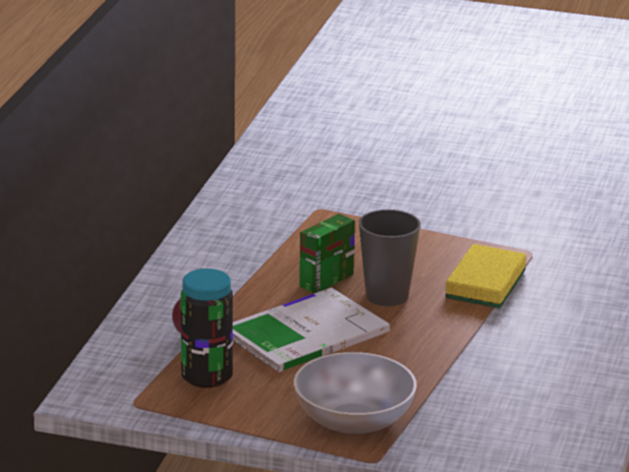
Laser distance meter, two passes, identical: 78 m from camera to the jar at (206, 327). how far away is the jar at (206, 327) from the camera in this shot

That 78 m doesn't fit this picture. I'd estimate 2.93 m.

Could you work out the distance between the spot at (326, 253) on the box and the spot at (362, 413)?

0.39 m

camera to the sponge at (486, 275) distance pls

3.19 m

